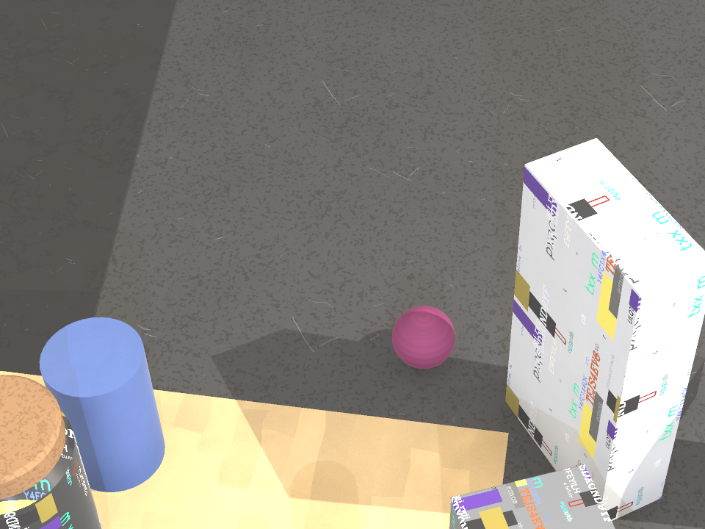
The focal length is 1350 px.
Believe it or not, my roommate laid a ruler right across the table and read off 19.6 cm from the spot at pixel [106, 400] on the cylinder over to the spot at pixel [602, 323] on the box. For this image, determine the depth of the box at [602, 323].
48.6 cm.
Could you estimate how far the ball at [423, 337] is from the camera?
59.7 cm.
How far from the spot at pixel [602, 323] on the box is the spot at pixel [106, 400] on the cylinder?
19.6 cm.
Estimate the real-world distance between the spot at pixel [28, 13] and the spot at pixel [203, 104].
123.3 cm.
